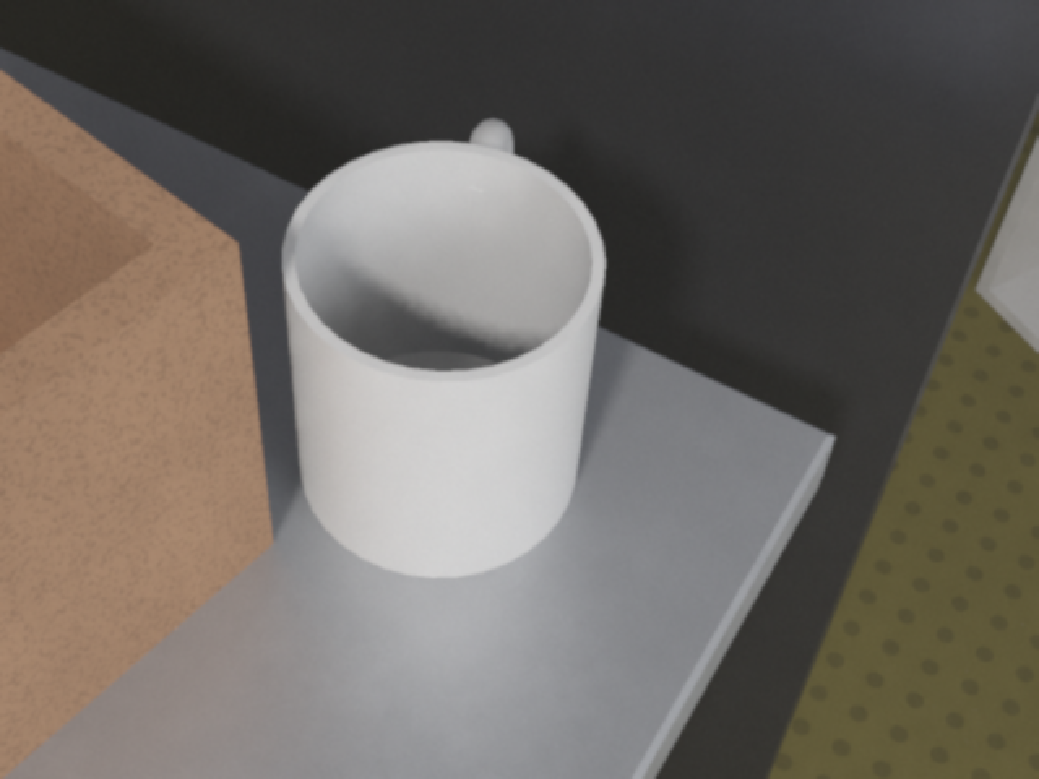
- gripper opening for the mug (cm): 8
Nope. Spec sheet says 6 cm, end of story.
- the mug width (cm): 6
